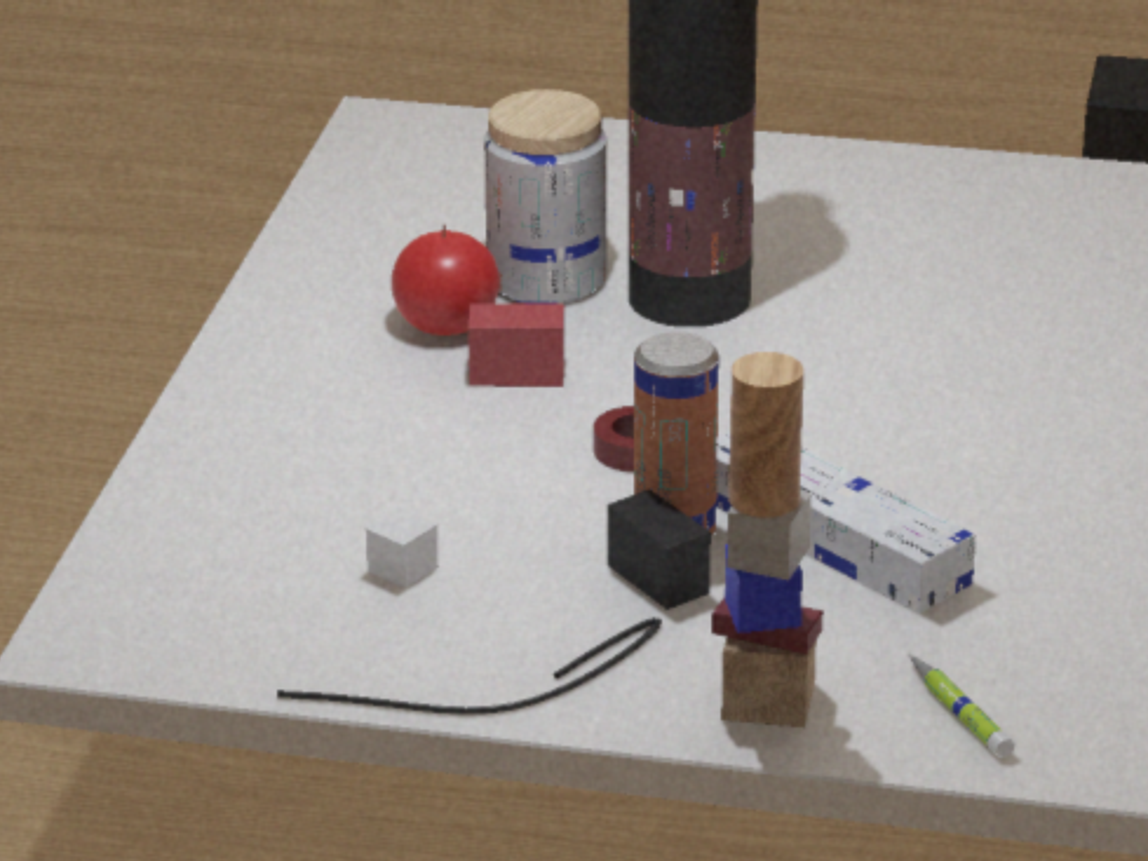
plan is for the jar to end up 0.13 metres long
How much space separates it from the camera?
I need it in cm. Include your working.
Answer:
Physical span ≈ 15.0 cm
Edge pixels: (544, 90), (544, 303)
Span in pixels = 303 - 90 = 213 px
Focal length ≈ 3780 px
Depth = focal length · physical span / span in pixels = 3780 · 15.0 / 213 = 266.2 cm
